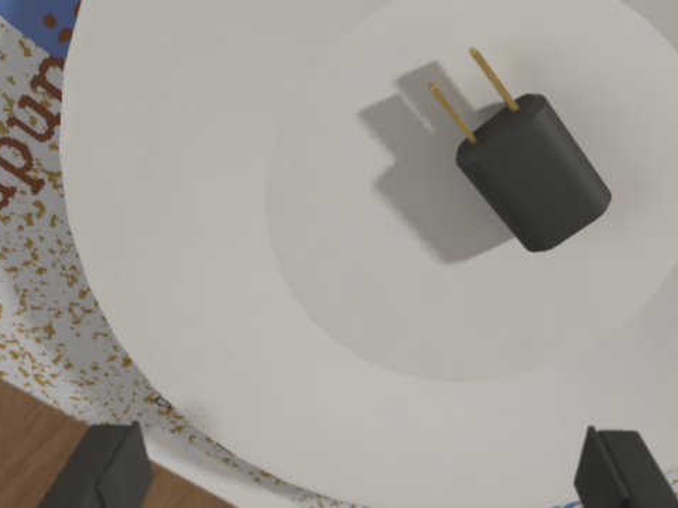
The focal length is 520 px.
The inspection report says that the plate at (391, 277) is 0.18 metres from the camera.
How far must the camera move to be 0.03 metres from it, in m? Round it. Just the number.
0.15
